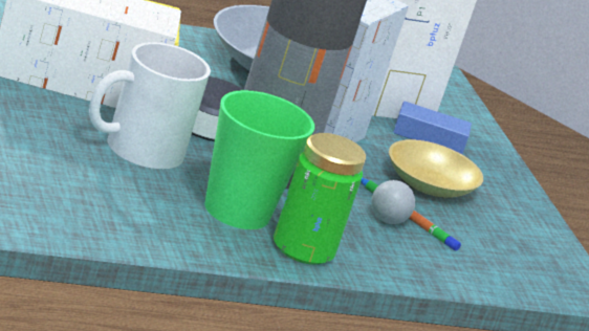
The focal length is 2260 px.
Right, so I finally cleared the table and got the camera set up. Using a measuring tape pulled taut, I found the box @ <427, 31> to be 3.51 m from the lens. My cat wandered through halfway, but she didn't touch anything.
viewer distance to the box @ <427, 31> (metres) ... 3.51
